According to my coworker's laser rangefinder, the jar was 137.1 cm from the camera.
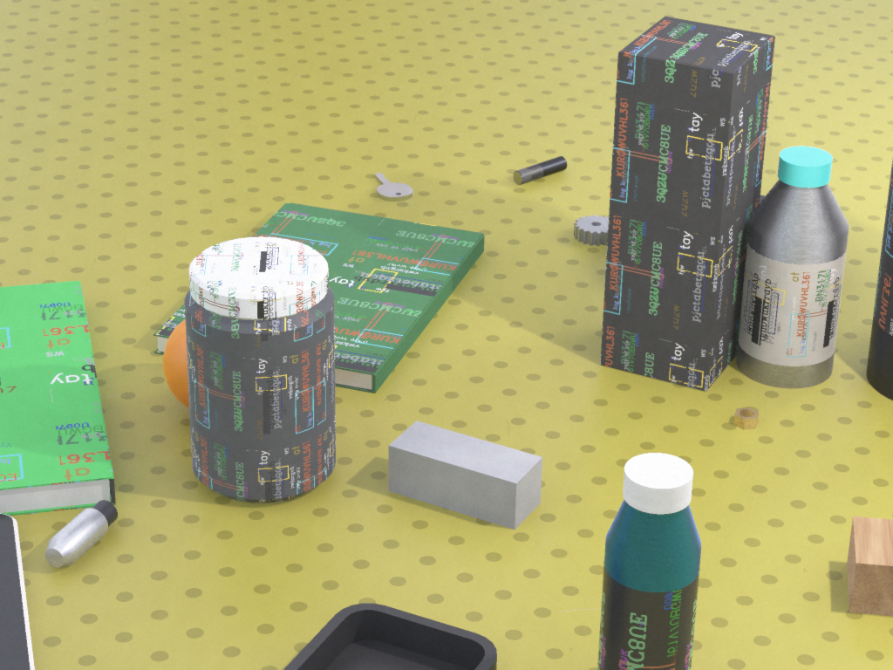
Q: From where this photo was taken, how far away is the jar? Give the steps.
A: Depth ≈ 137.1 cm (your figure)
No estimate is needed, so the answer is 137.1 cm.
